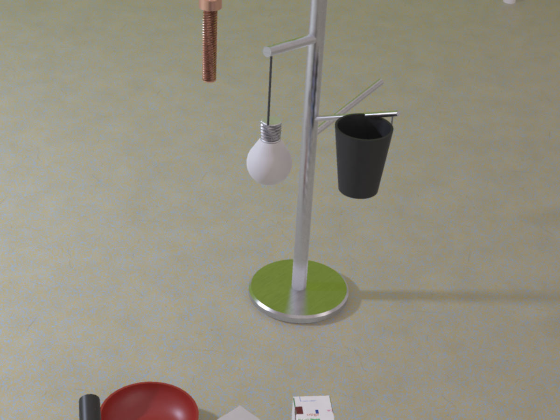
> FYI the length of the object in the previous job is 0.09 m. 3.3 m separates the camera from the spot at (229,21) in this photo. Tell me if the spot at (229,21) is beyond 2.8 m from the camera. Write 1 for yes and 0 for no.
1
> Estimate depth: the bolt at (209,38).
2.06 m
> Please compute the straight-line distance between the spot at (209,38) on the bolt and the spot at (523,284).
0.79 m
